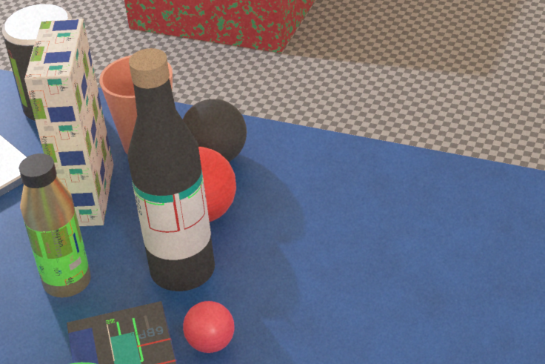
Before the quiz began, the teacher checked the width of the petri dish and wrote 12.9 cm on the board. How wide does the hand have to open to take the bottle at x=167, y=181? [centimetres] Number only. 5.8
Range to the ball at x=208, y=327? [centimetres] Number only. 90.4
